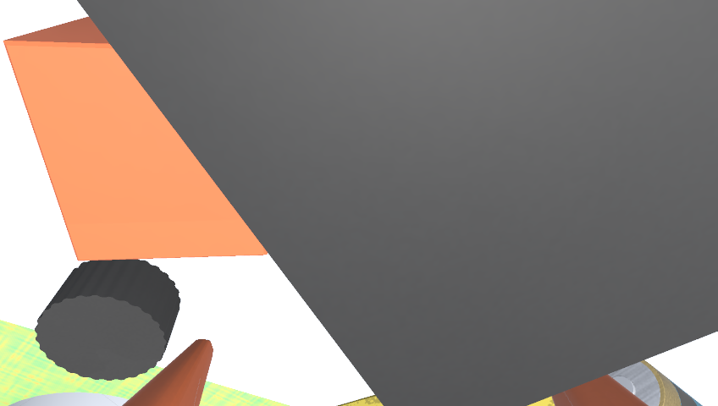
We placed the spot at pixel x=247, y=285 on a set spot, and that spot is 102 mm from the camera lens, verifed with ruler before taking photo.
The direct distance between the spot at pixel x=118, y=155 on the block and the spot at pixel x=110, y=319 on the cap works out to 45 mm.
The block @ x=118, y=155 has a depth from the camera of 57 mm.
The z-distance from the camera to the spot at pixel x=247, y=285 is 102 mm.
